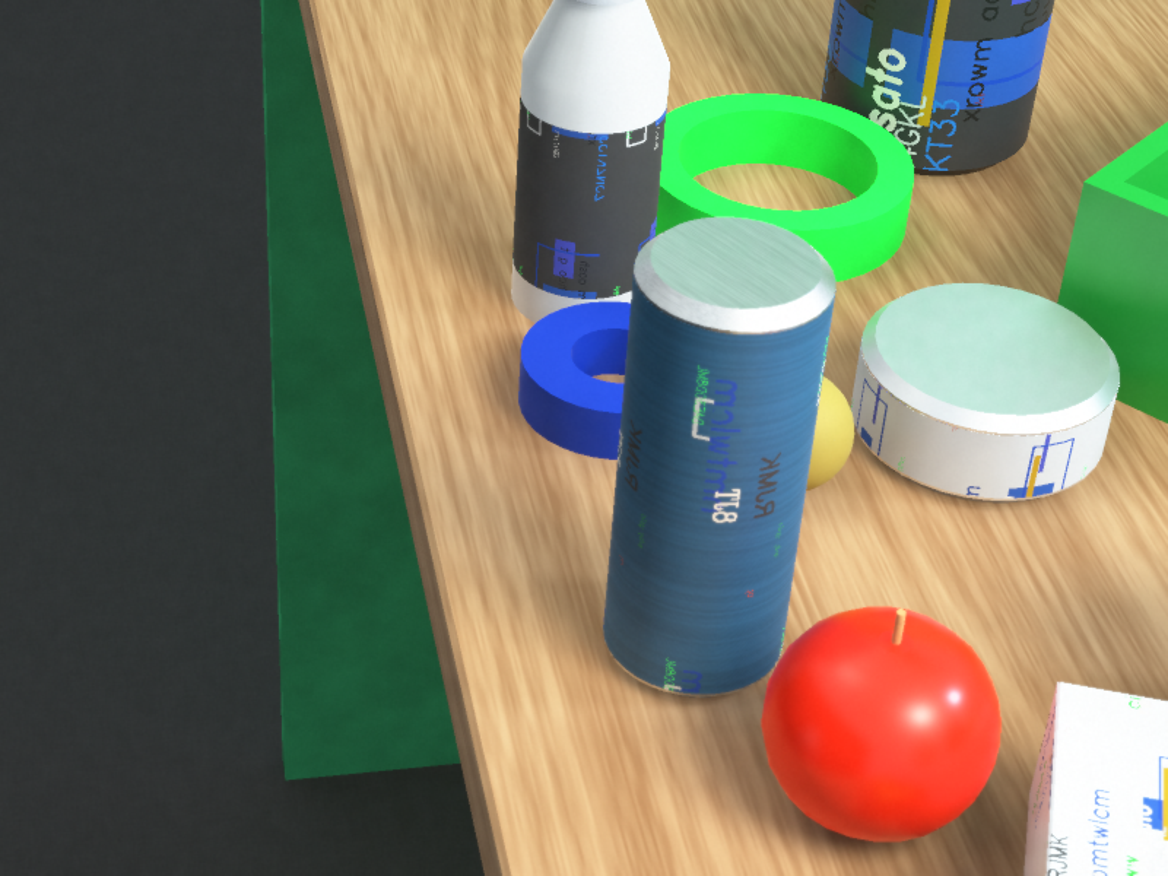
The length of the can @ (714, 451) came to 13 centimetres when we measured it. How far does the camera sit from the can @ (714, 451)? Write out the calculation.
Physical size = 13.0 cm, as given
Endpoints: (698, 697), (739, 217)
Apparent size = sqrt((739 - 698)^2 + (697 - 217)^2) = 482 px
Focal length ≈ 2260 px
Distance from the camera = focal length * physical size / apparent size = 2260 * 13.0 / 482 = 61.0 cm
